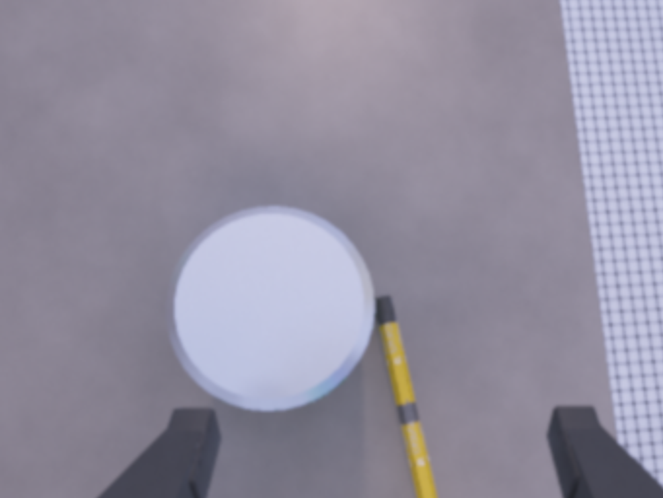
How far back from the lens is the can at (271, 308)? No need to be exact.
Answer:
22 centimeters
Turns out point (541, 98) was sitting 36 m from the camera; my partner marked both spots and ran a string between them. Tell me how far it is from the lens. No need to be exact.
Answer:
I think there's been a mix-up: it looks like 36 centimeters, not 36 m.
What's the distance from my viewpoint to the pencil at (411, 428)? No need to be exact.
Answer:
31 centimeters
